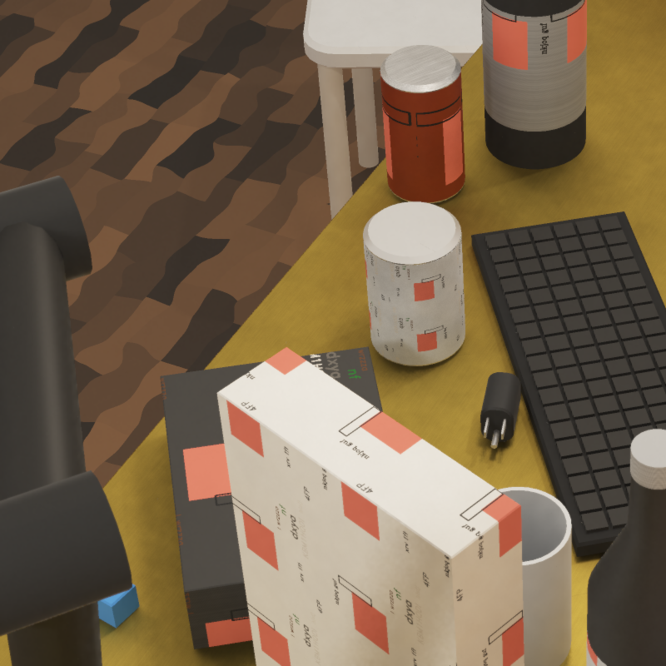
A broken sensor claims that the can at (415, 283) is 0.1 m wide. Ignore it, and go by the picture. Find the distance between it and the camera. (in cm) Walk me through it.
Actual size ≈ 7.2 cm
Edges: (367, 287), (463, 280)
Size in pixels = √((463 - 367)² + (287 - 280)²) = 96 px
Focal length ≈ 2190 px
Depth = focal length · actual size / size in pixels = 2190 · 7.2 / 96 = 164.2 cm
